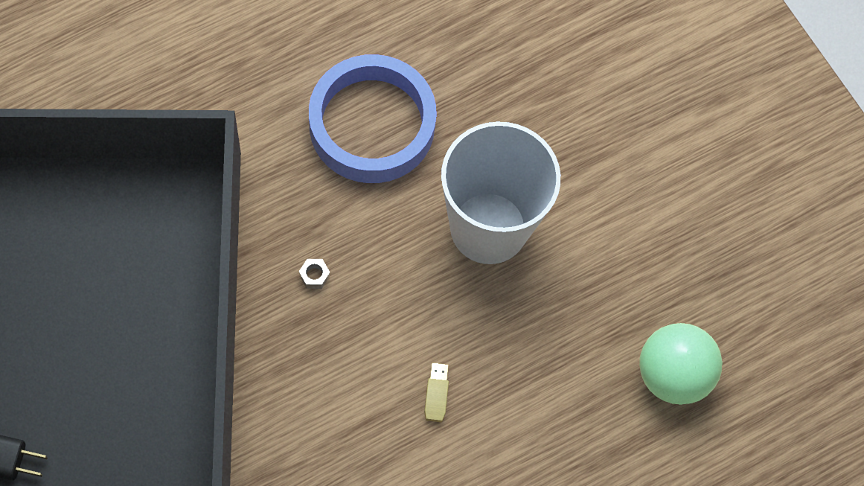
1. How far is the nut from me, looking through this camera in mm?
1172 millimetres
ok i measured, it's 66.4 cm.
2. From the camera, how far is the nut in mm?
664 millimetres
